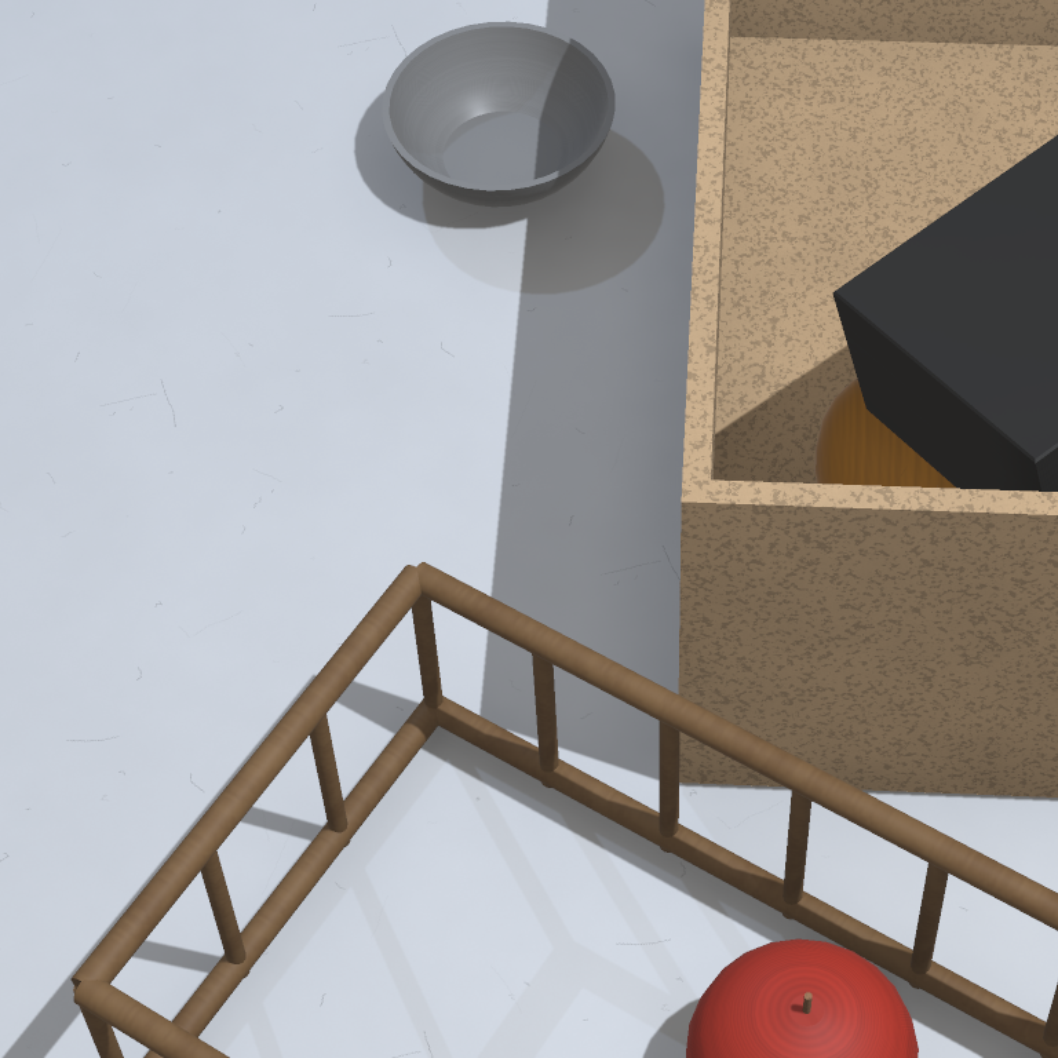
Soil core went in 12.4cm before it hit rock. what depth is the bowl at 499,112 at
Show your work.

Actual size ≈ 9.5 cm
Opposite edges: (382, 114), (613, 114)
Apparent size = 613 − 382 = 231 px
Focal length ≈ 2650 px
Distance from the camera = focal length × actual size / apparent size = 2650 × 9.5 / 231 = 109.0 cm
